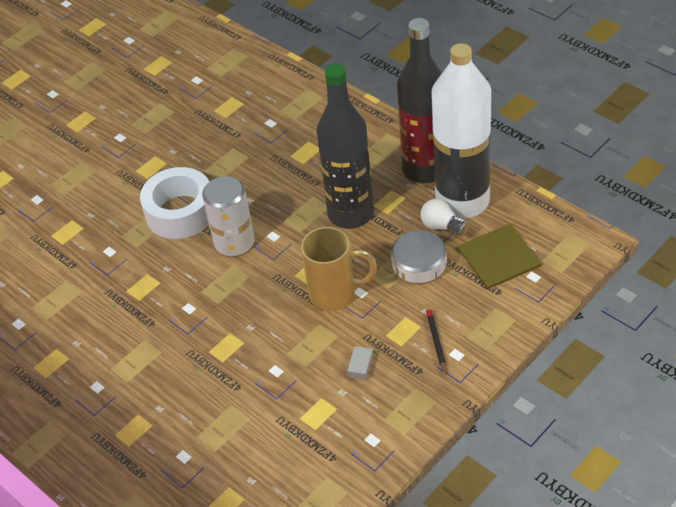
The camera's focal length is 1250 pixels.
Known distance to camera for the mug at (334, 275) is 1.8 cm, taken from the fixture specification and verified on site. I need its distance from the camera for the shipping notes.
That 1.8 cm doesn't fit this picture. I'd estimate 1.84 meters.
